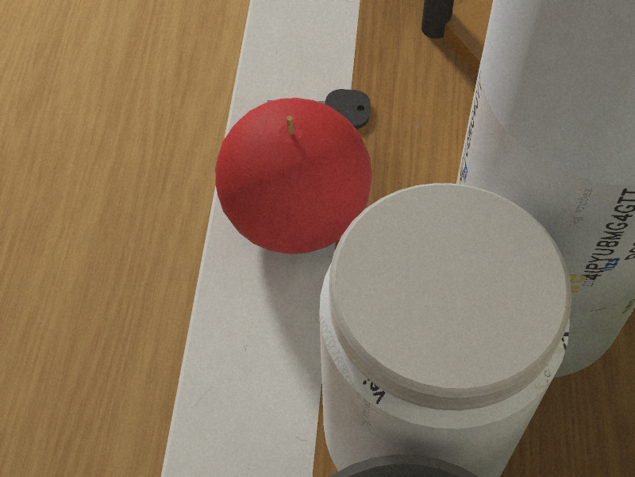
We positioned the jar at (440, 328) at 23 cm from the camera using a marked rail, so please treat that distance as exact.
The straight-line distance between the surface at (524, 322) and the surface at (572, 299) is 6.4 cm.
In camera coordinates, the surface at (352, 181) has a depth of 33.8 cm.
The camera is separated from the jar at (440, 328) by 23 cm.
